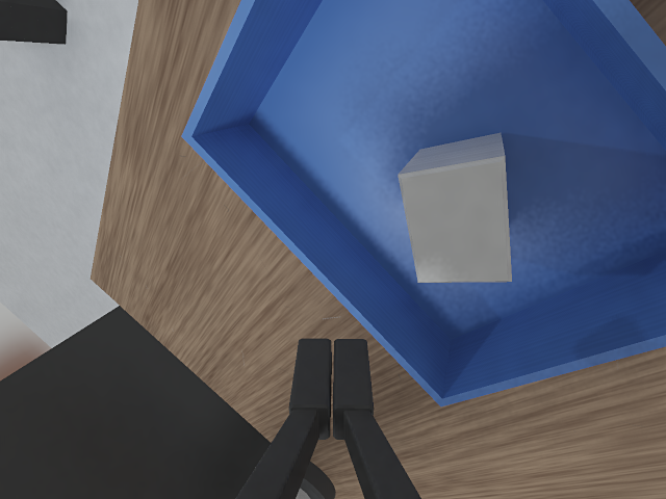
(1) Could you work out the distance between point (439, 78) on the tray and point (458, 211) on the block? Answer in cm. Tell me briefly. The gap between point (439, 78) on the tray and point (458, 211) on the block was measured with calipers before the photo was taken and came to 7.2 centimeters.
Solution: The stated value is 7.2 centimeters.
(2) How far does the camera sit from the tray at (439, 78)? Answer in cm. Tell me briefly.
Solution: The camera is 14.9 centimeters from the tray at (439, 78).
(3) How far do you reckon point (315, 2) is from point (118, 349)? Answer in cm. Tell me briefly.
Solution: I get 60.2 centimeters.
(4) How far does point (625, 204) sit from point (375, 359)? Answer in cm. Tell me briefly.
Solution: 18.7 centimeters
